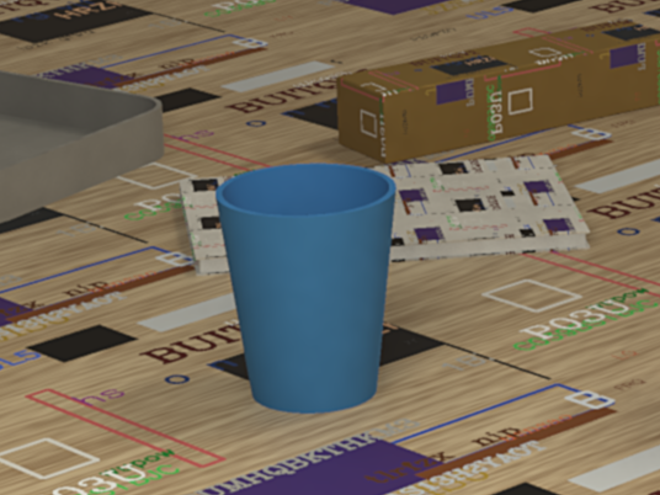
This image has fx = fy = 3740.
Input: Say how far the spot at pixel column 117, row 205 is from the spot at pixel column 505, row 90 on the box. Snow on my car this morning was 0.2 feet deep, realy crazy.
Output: Around 0.7 feet.
